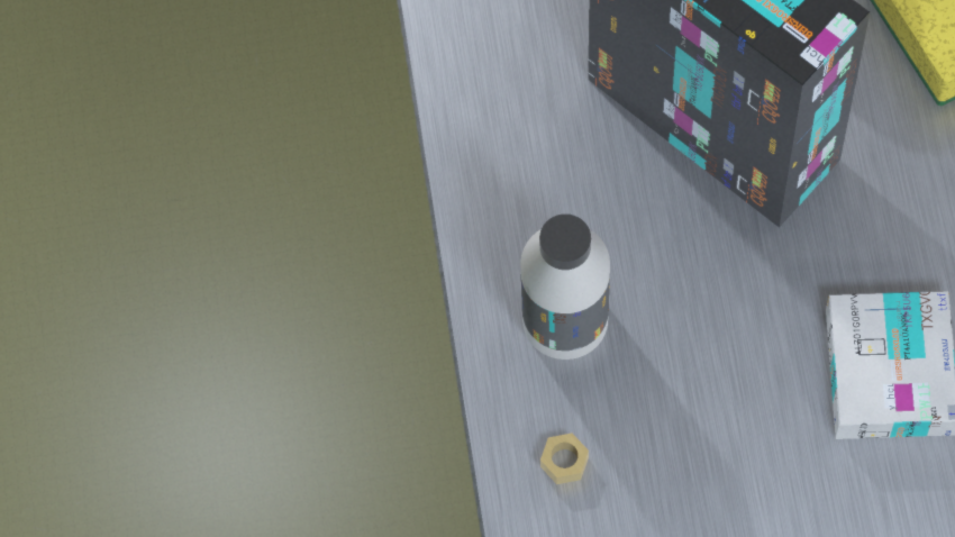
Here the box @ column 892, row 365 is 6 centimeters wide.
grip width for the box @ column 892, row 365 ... 6 centimeters.
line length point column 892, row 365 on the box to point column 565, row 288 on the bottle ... 17 centimeters.
